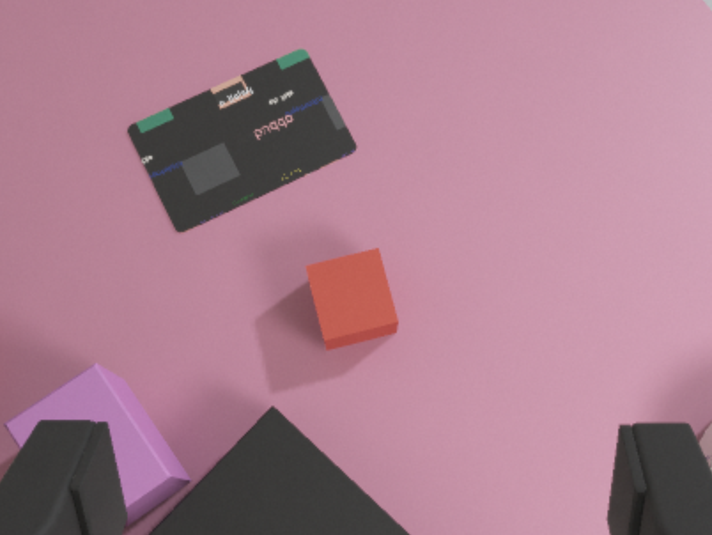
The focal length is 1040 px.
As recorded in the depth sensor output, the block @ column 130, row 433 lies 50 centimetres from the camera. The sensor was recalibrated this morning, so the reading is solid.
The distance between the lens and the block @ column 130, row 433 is 50 centimetres.
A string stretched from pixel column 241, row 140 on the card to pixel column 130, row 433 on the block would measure 19 centimetres.
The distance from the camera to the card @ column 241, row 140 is 60 centimetres.
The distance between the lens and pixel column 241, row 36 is 62 centimetres.
